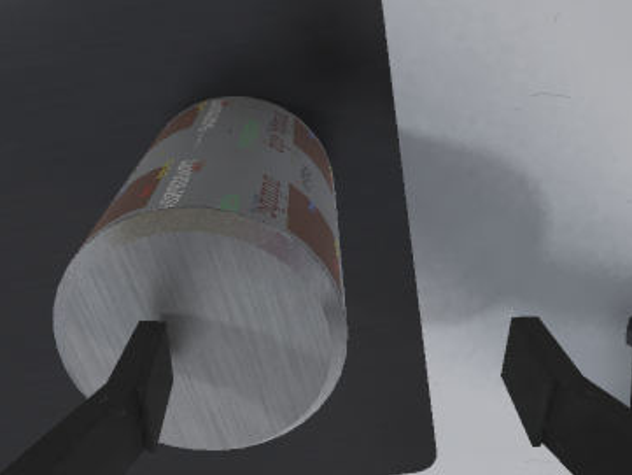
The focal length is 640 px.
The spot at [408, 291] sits 278 millimeters from the camera.
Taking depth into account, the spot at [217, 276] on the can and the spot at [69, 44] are 132 millimeters apart.
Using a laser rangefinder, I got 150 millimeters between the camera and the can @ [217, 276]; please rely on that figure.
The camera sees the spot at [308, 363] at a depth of 162 millimeters.
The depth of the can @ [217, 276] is 150 millimeters.
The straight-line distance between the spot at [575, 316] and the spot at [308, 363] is 175 millimeters.
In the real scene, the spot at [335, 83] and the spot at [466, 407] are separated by 172 millimeters, point to point.
